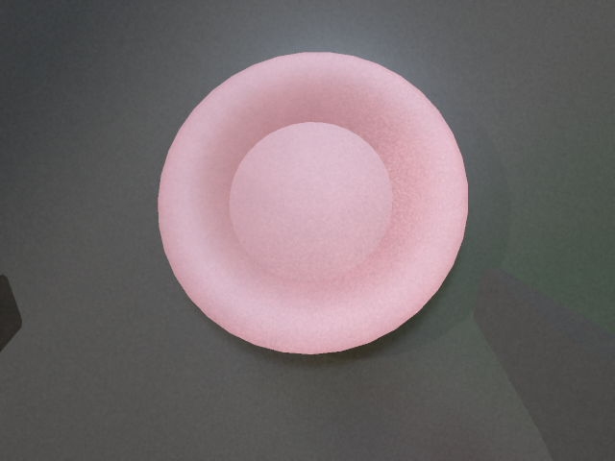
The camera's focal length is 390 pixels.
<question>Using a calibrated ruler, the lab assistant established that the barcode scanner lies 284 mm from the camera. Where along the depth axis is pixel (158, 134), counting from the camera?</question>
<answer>212 mm</answer>
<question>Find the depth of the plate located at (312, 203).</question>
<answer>192 mm</answer>
